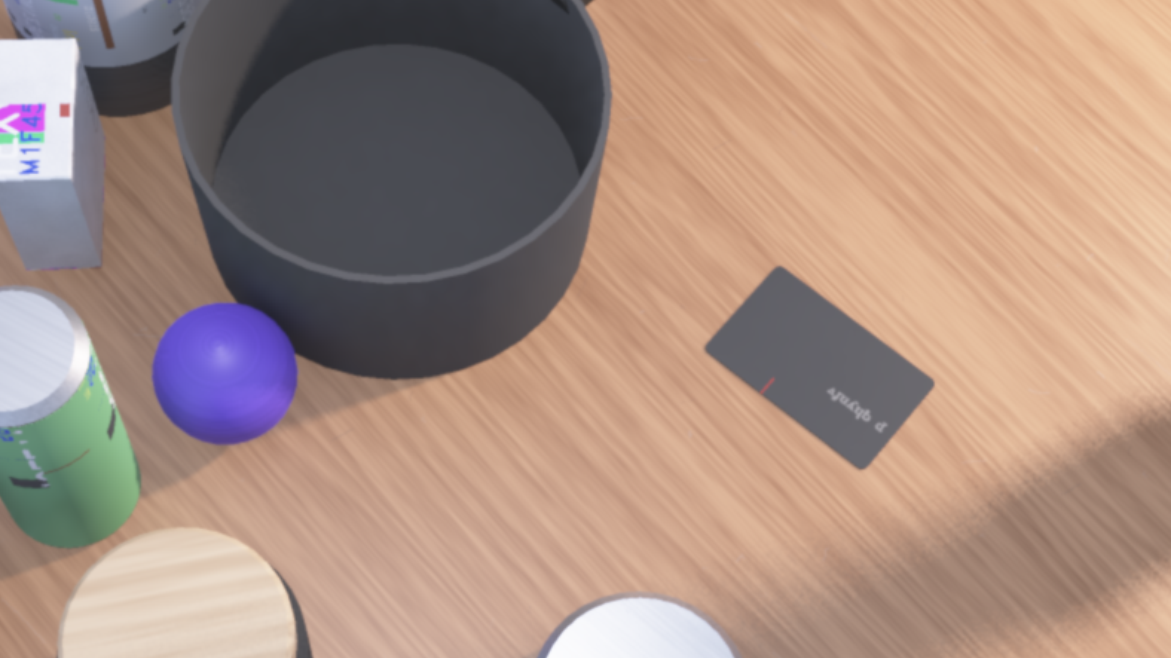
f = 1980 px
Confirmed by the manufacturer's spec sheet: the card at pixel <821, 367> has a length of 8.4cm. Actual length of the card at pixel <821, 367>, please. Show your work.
Real size ≈ 8.4 cm, as given
Answer: 8.4 cm
